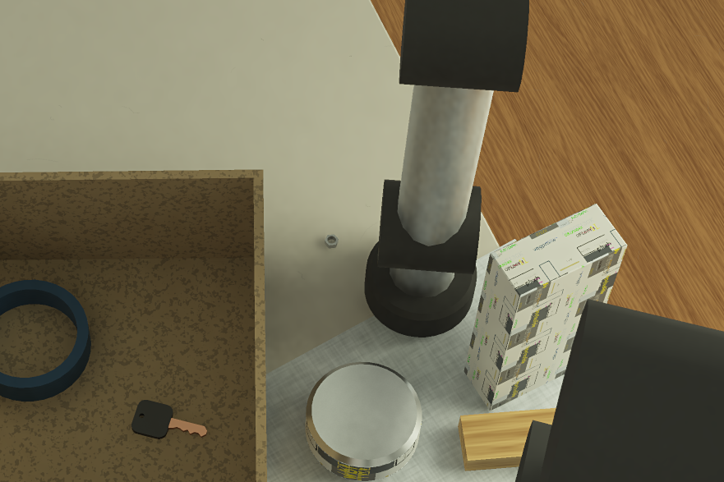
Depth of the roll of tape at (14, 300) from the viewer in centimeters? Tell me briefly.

I'd say 136 centimetres.

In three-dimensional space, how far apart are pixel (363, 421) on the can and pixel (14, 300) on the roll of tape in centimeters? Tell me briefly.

About 29 centimetres, straight-line.

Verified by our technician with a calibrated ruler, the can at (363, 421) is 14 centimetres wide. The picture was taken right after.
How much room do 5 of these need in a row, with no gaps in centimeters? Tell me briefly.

That comes to 70 centimetres.

